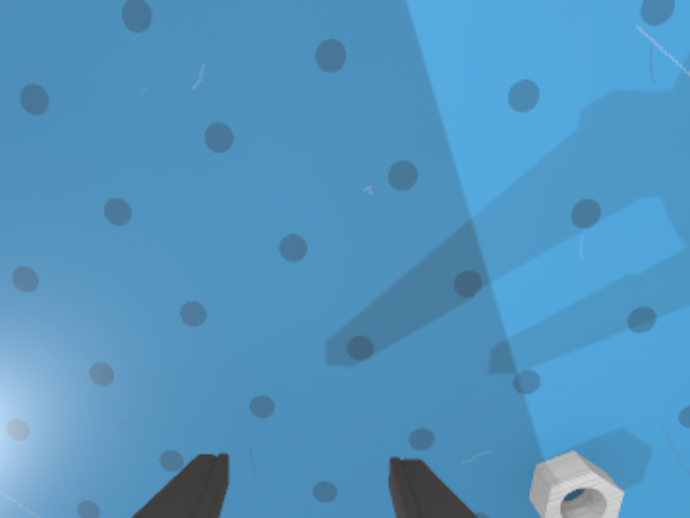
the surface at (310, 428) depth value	13 centimeters.
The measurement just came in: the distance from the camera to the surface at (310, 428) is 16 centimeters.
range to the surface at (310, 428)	16 centimeters.
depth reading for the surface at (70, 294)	15 centimeters.
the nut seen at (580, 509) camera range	16 centimeters.
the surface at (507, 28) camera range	14 centimeters.
